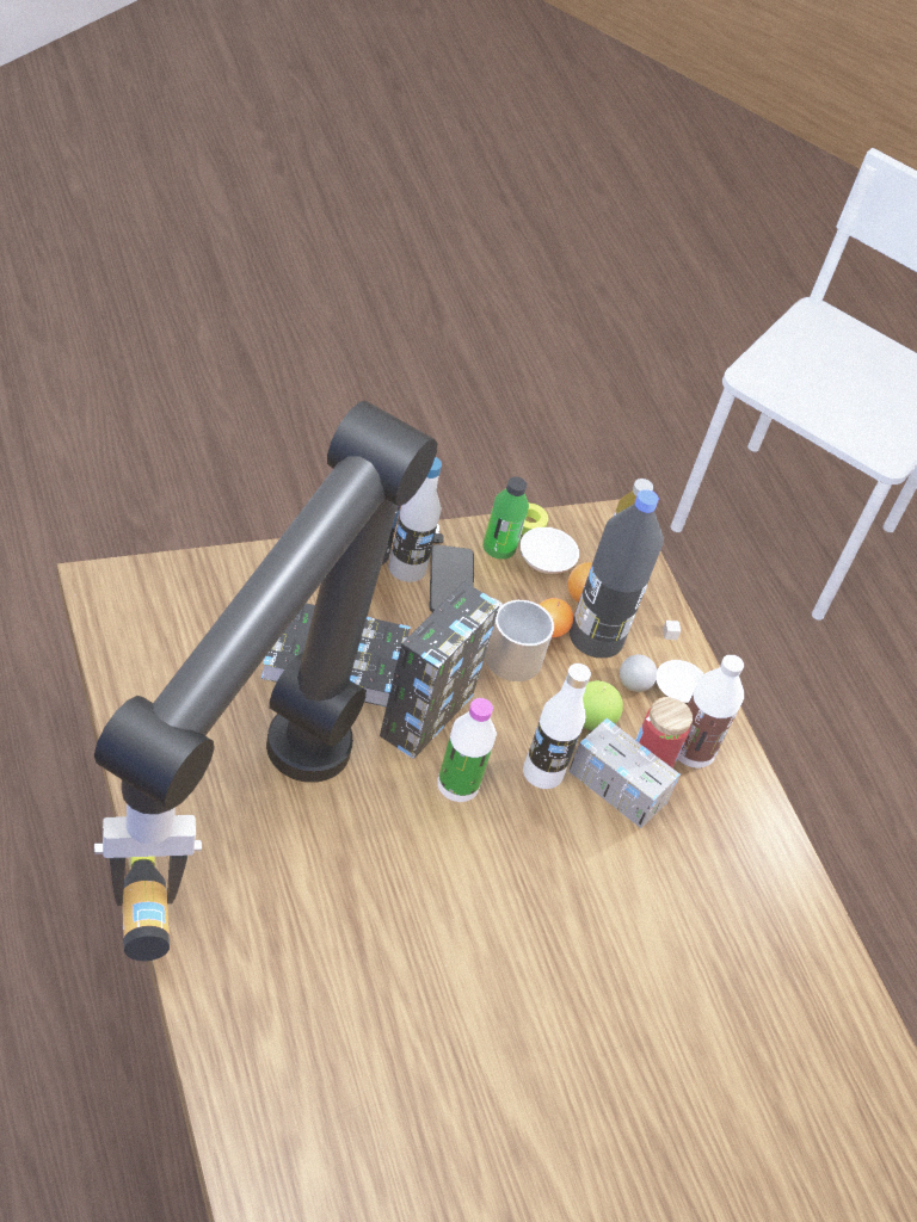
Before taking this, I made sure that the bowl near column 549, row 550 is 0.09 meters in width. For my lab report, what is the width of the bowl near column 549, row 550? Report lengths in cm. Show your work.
Physical size = 9.0 cm (given)
Answer: 9.0 cm
